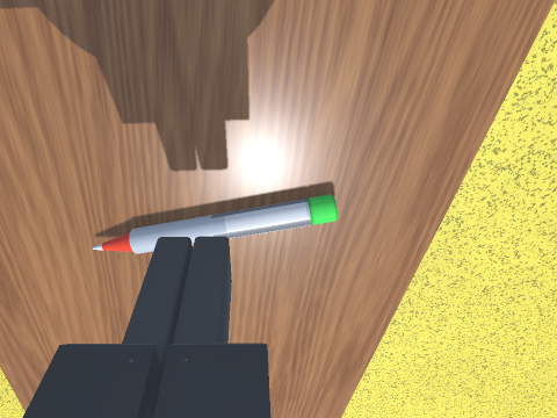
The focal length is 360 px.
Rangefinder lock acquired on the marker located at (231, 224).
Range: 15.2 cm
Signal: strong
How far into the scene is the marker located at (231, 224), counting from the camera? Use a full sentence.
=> Relative to the camera, the marker located at (231, 224) sits at a depth of 15.2 cm.
